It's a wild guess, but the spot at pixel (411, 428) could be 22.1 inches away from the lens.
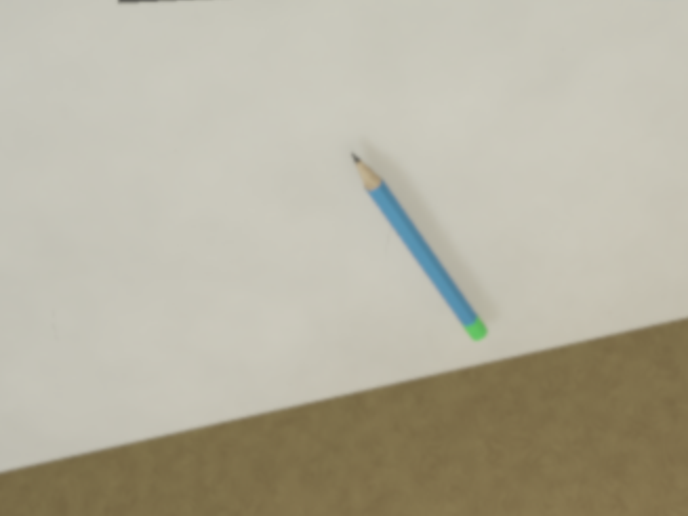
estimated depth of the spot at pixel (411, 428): 28.1 inches.
